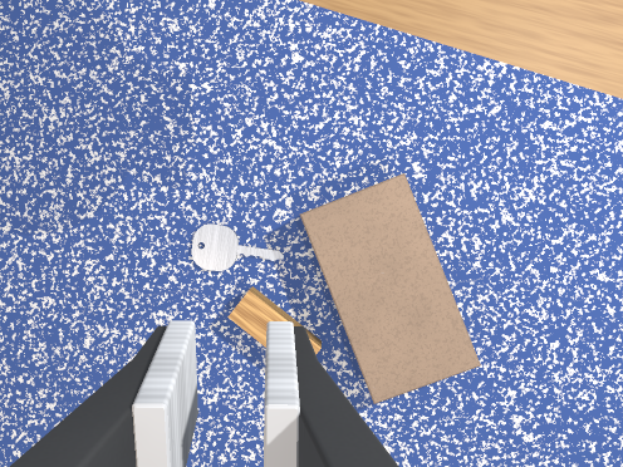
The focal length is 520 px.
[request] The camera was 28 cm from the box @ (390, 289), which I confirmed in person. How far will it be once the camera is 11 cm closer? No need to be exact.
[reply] 17 cm
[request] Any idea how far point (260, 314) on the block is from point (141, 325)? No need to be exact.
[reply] 8 cm
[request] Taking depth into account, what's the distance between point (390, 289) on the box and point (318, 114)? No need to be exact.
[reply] 11 cm
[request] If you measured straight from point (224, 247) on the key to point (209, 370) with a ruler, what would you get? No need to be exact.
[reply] 8 cm
